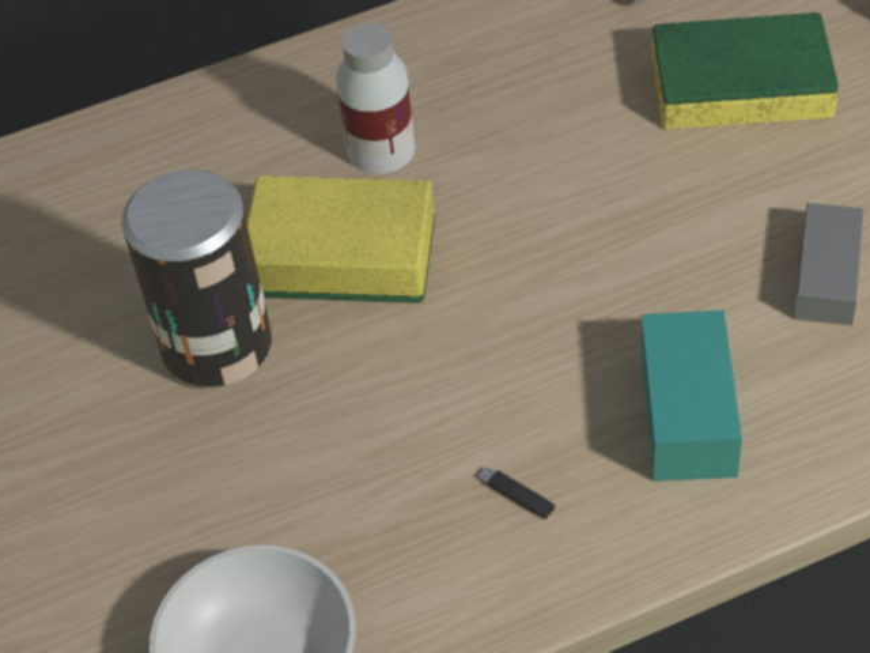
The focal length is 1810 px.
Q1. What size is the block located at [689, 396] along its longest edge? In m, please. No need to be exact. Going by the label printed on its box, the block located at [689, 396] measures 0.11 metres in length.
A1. 0.11 metres

